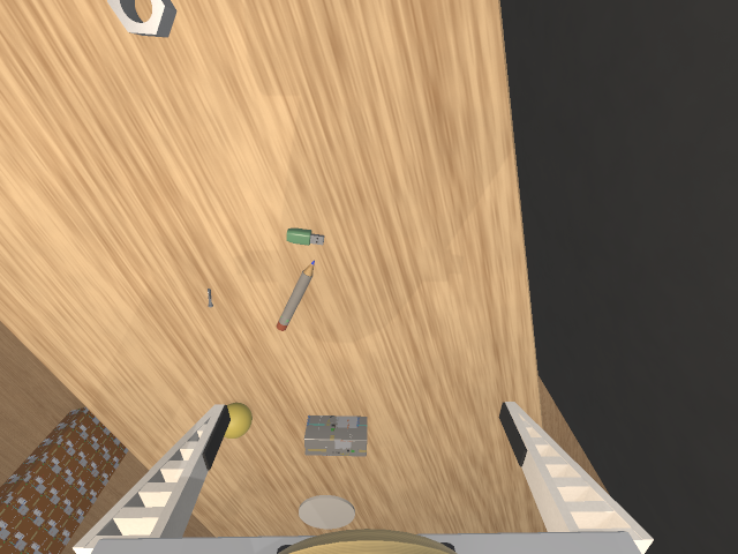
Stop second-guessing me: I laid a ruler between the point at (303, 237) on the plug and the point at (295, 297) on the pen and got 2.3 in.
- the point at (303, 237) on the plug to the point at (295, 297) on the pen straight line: 2.3 in
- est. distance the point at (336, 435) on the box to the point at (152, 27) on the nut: 14.5 in
